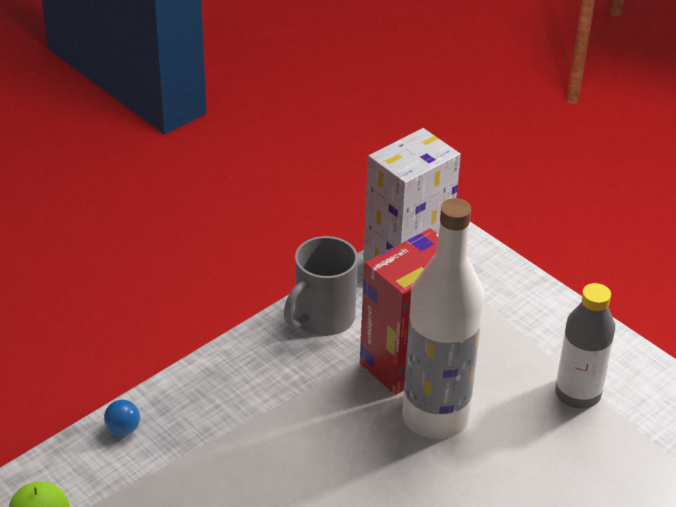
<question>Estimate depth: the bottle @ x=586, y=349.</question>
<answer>1.61 metres</answer>
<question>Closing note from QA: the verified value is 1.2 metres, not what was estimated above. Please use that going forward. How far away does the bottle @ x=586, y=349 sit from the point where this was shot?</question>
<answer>1.2 metres</answer>
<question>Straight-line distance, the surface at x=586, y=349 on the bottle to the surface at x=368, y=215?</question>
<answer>0.25 metres</answer>
